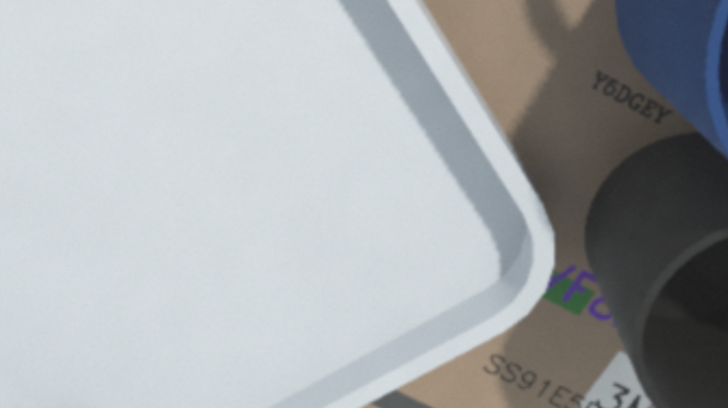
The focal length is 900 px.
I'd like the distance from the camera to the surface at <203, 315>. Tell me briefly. The surface at <203, 315> is at a depth of 14.7 inches.
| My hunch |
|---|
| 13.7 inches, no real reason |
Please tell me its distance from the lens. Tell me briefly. The surface at <203, 315> sits 14.7 inches from the camera.
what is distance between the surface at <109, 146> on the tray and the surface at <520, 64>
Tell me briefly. From the surface at <109, 146> on the tray to the surface at <520, 64> it is 6.3 inches.
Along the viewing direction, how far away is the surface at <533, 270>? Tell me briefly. The distance from the camera to the surface at <533, 270> is 13.1 inches.
